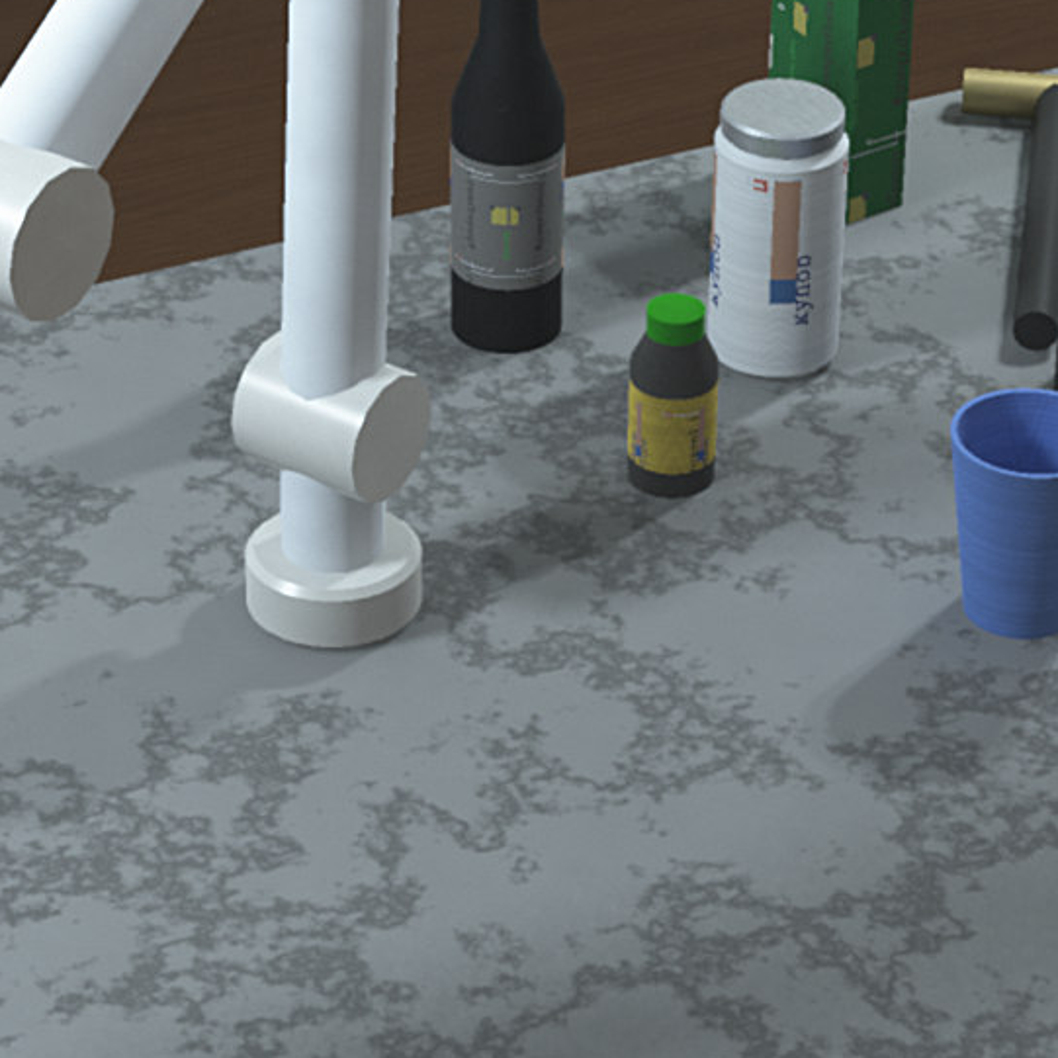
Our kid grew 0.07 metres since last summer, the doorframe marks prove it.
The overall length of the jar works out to 0.16 metres.
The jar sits 2.52 metres from the camera.
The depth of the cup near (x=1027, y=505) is 2.32 metres.
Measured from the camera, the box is 2.66 metres away.
